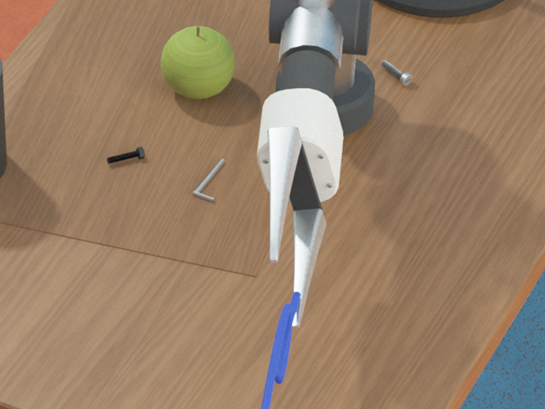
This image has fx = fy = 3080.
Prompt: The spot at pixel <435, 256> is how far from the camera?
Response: about 8.4 ft

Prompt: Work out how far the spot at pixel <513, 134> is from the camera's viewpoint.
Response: about 8.8 ft

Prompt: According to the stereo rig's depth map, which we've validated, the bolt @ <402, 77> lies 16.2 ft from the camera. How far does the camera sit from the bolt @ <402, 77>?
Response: 16.2 ft

